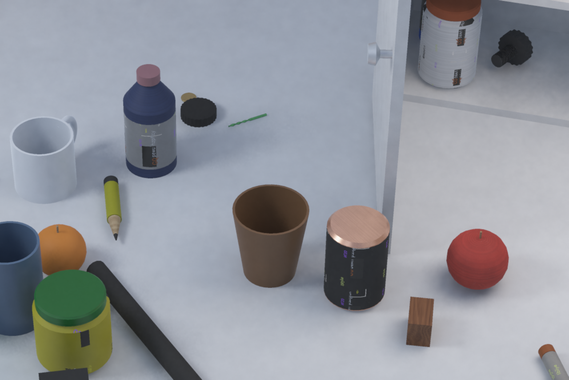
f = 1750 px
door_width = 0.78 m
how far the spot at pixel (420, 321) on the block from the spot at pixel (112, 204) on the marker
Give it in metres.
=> 0.43 m.
